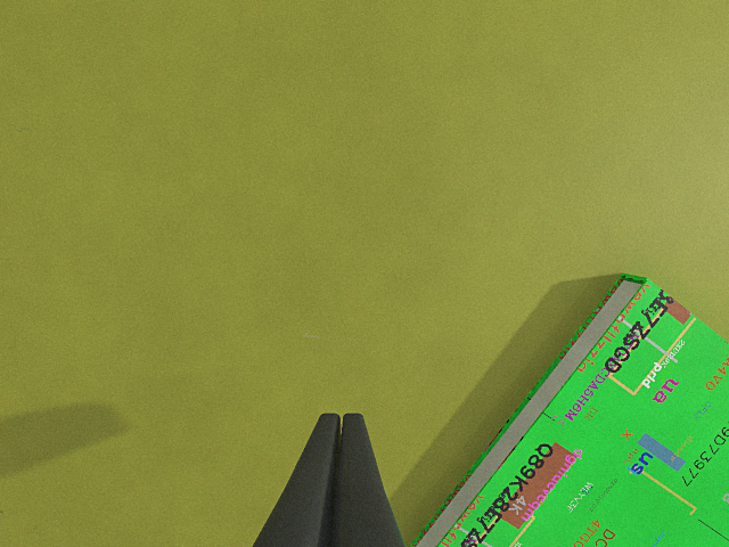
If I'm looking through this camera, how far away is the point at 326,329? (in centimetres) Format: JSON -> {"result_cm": 16.5}
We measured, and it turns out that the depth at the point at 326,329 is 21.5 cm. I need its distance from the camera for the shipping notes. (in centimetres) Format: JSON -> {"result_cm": 21.5}
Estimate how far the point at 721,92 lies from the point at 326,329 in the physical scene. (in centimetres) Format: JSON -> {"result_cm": 25.4}
